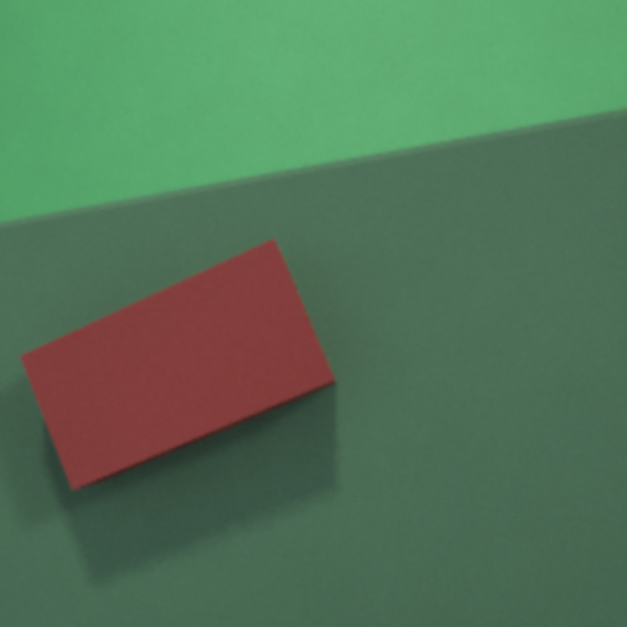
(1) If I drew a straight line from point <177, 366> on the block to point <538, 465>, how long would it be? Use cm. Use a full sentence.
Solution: A string stretched from point <177, 366> on the block to point <538, 465> would measure 7.7 centimeters.
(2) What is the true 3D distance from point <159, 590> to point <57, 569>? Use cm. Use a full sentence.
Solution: Measured point to point, point <159, 590> and point <57, 569> are 2.5 centimeters apart.
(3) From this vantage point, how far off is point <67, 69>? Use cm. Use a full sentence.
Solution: The camera sees point <67, 69> at a depth of 118.7 centimeters.
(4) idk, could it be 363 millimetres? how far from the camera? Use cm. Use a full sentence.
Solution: The range from the camera to point <67, 69> is 118.7 centimeters.
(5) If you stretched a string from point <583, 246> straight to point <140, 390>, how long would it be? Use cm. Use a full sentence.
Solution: Measured in 3D, the distance from point <583, 246> to point <140, 390> is 9.4 centimeters.
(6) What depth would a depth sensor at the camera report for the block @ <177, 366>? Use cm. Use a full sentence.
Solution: The distance from the camera to the block @ <177, 366> is 17.3 centimeters.
